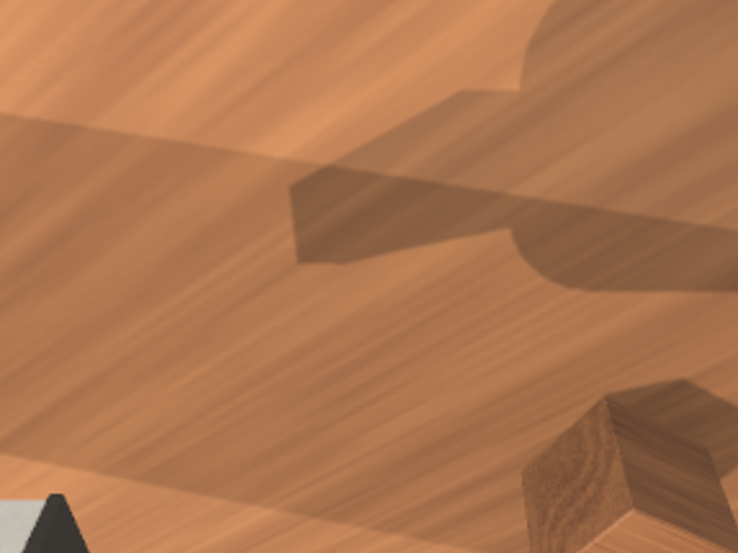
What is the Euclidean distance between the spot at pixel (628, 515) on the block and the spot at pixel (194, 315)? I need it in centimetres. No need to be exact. 9 centimetres
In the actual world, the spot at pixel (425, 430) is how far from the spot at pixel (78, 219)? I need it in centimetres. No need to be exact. 9 centimetres
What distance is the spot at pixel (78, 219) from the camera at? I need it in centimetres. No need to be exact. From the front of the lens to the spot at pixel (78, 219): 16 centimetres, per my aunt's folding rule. 16 centimetres
